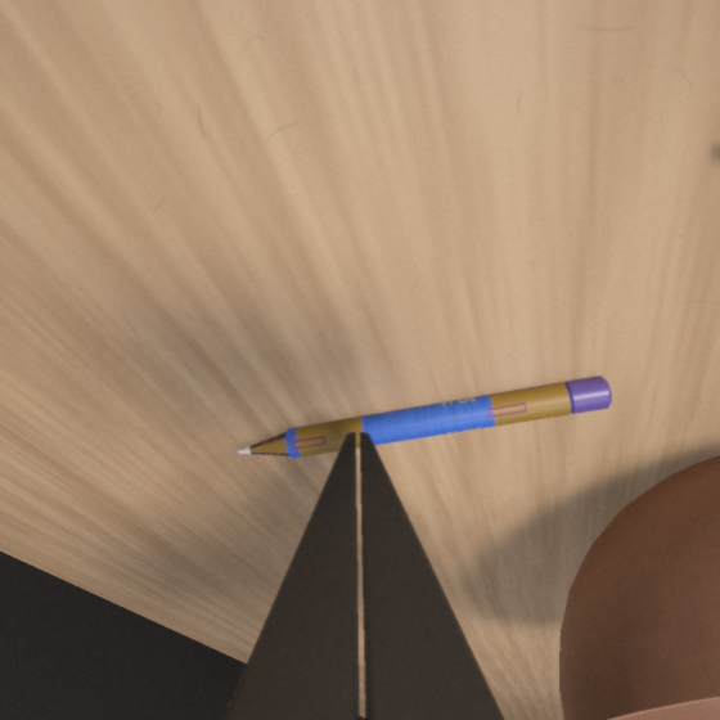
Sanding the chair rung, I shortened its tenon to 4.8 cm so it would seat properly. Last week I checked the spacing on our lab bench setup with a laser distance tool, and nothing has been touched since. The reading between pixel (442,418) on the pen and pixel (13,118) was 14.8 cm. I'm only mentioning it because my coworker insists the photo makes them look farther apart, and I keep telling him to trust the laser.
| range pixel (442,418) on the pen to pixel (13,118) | 14.8 cm |
